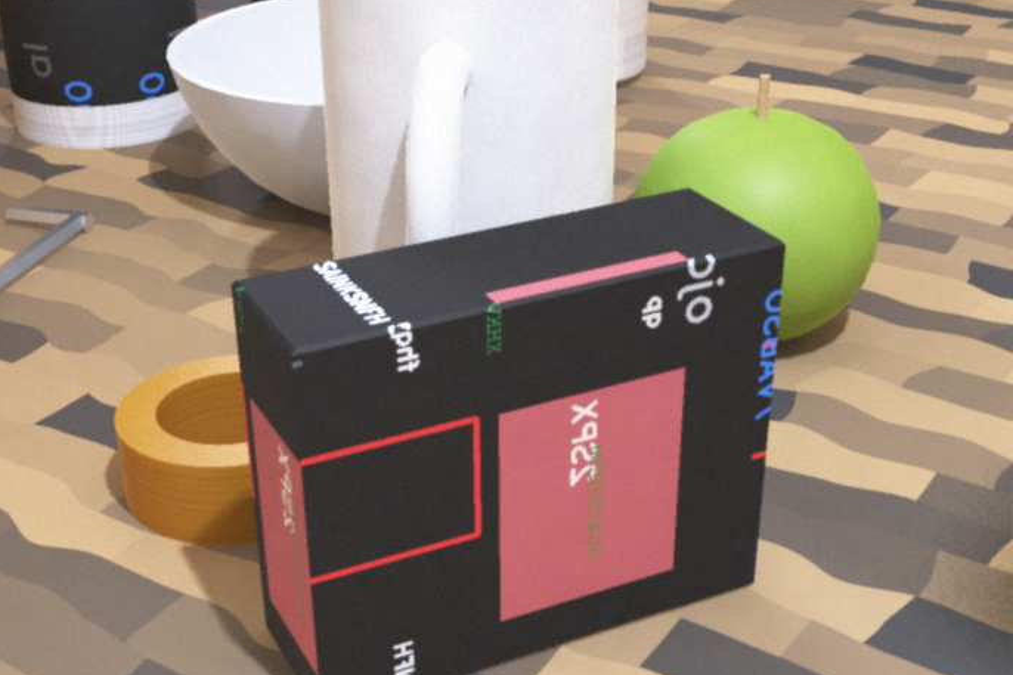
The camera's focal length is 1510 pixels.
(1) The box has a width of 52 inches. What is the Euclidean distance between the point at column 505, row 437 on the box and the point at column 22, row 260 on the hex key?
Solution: approx. 8.9 inches
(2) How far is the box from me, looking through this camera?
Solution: approx. 9.9 inches
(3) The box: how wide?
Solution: That 52 inches doesn't fit this picture. I'd estimate 3.7 inches.
